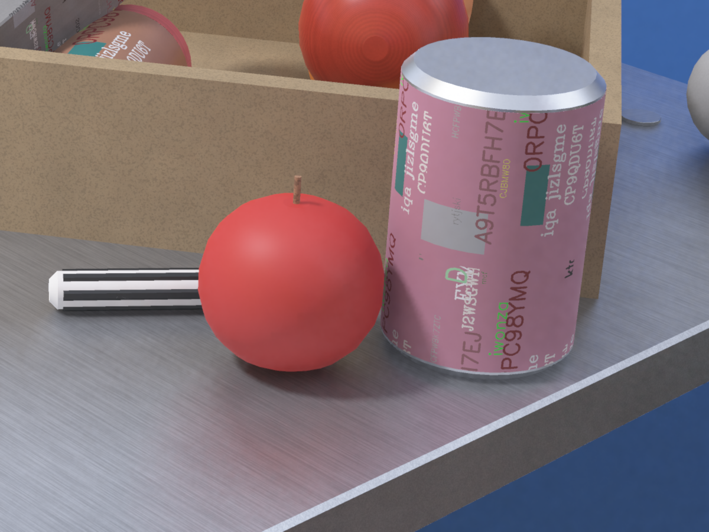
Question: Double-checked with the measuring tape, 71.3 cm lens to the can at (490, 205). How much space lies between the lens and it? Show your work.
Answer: Distance from the camera = 71.3 cm (as stated)
So the depth is 71.3 cm.
